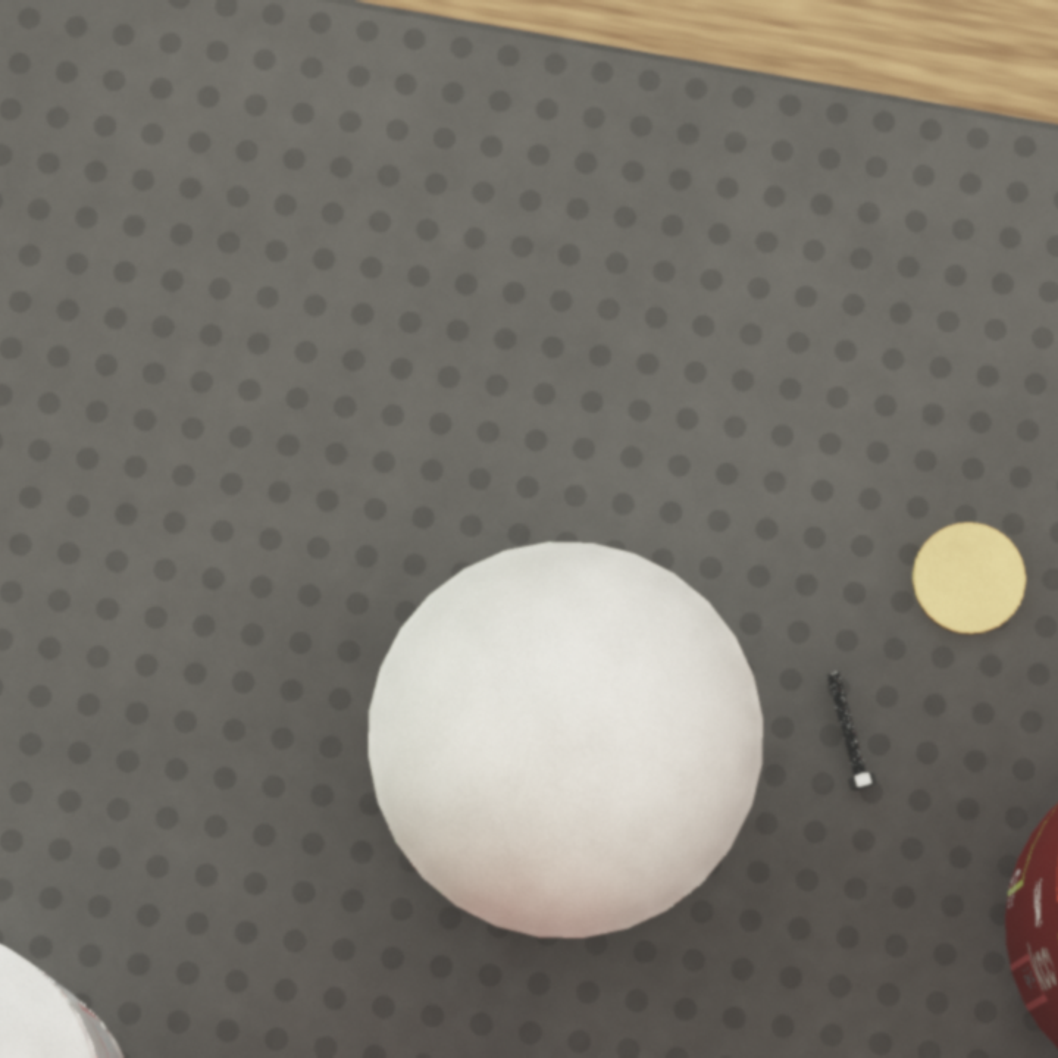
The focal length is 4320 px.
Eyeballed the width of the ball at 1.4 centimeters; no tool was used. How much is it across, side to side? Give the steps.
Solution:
Distance from the camera: about 79.9 cm
Edges: (369, 739), (761, 739)
Size in pixels = 761 - 369 = 392 px
Real size = distance from the camera * size in pixels / focal length = 79.9 * 392 / 4320 = 7.3 cm
